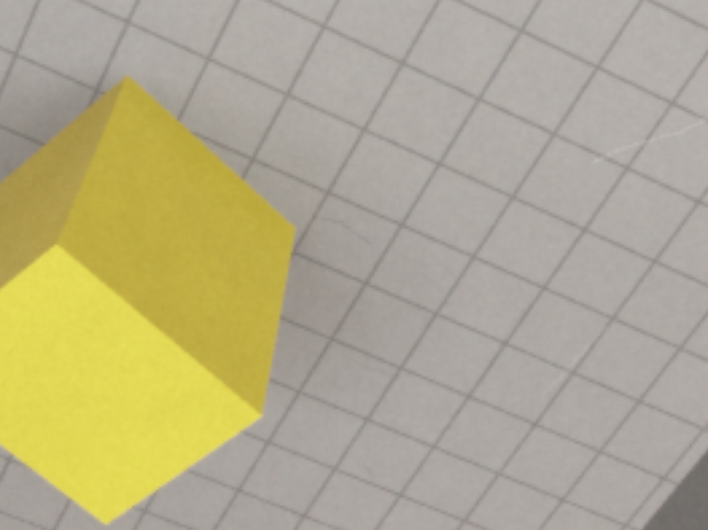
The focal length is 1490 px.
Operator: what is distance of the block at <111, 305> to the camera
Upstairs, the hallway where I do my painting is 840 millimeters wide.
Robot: ~310 millimeters
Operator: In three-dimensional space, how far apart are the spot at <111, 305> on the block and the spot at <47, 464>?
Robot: ~48 millimeters
